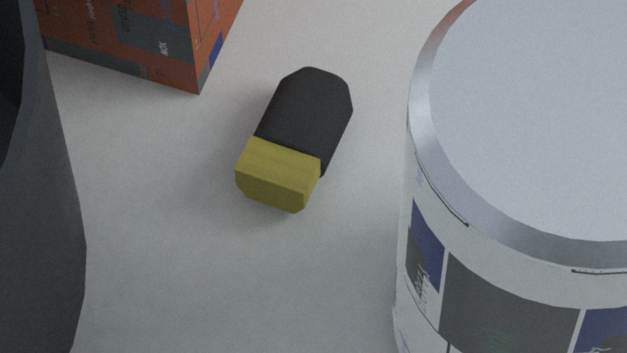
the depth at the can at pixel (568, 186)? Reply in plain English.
Looks like 12.2in.

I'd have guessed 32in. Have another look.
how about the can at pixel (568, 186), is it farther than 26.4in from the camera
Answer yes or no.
No

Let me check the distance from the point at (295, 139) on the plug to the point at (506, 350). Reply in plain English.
approx 4.1in

